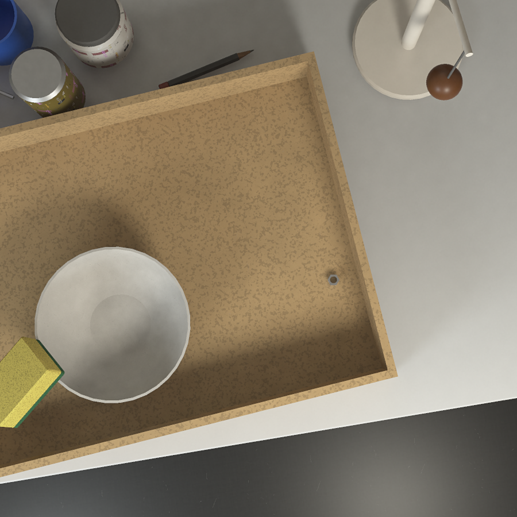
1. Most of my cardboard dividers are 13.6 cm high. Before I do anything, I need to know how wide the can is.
Roughly 6.3 cm.
